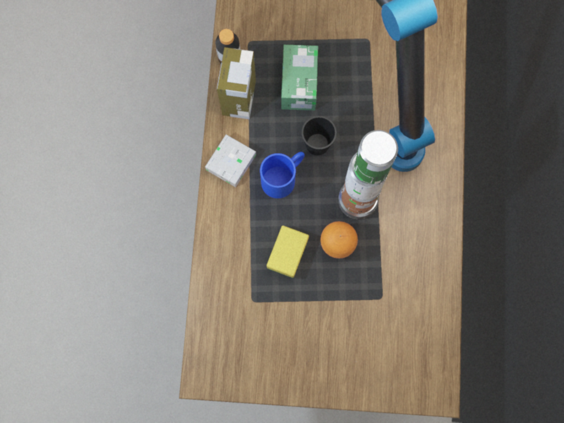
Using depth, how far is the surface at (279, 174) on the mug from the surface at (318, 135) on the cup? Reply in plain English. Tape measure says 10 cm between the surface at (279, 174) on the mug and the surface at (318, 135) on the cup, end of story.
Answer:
Taking depth into account, the surface at (279, 174) on the mug and the surface at (318, 135) on the cup are 10 cm apart.
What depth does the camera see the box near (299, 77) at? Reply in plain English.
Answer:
The depth of the box near (299, 77) is 144 cm.
